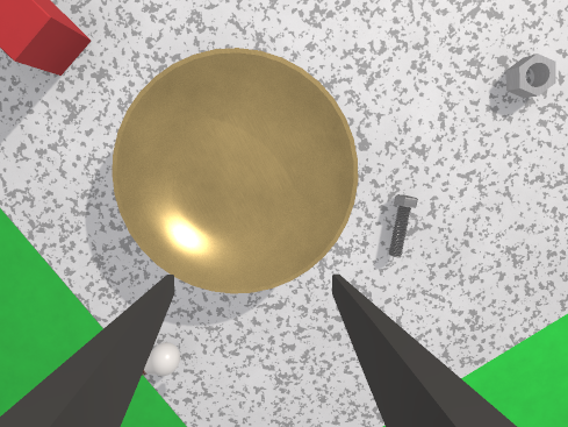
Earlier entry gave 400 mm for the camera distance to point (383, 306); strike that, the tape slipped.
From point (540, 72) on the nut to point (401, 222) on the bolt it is 149 mm.
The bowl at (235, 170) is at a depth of 257 mm.
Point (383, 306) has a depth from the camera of 296 mm.
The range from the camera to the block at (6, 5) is 179 mm.
